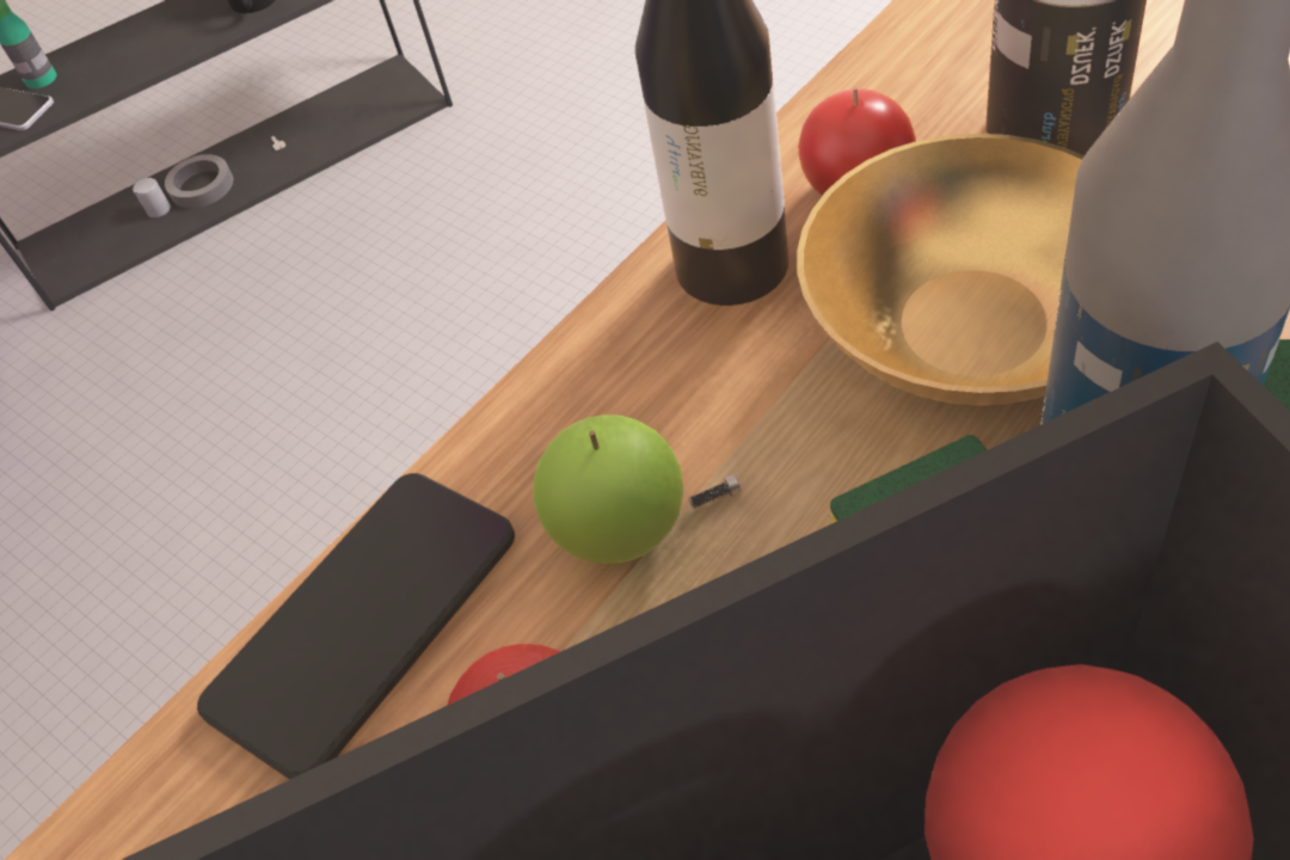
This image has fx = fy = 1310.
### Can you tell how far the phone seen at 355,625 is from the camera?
564 mm

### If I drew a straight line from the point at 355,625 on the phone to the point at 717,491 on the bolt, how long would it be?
168 mm

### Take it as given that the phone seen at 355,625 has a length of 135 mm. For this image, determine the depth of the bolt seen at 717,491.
560 mm

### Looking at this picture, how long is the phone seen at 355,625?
135 mm

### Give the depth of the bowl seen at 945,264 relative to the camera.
630 mm

